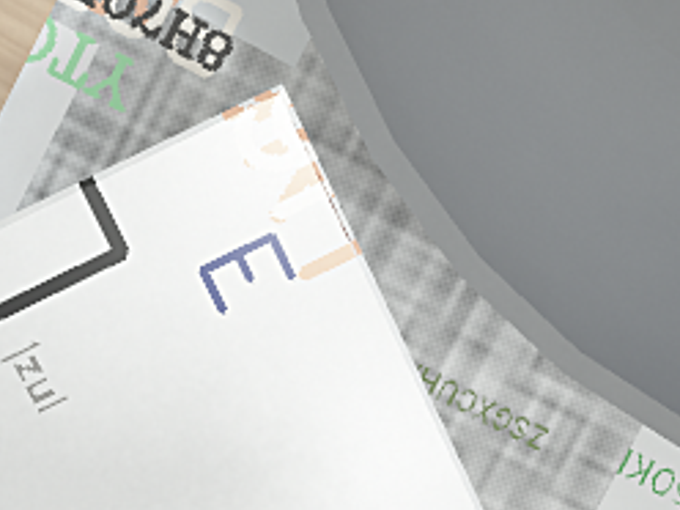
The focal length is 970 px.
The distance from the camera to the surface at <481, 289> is 4 inches.
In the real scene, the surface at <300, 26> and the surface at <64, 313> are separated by 3 inches, point to point.
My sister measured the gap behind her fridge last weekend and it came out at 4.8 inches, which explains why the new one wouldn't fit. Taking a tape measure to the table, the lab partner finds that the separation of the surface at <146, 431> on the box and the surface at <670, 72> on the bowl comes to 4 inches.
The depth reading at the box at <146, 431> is 4 inches.
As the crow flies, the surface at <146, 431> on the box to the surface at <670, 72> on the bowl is 4 inches.
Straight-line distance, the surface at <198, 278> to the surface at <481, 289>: 1 inch.
